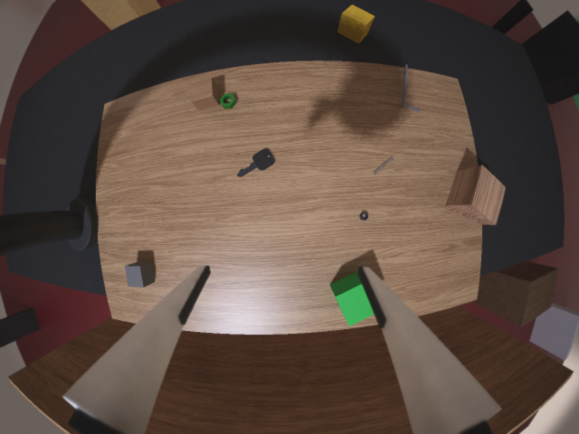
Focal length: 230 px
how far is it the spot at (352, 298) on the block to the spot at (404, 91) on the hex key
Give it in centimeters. 29.7 centimetres
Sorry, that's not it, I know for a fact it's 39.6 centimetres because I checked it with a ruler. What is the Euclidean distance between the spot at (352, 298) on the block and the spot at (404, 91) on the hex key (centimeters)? 39.6 centimetres
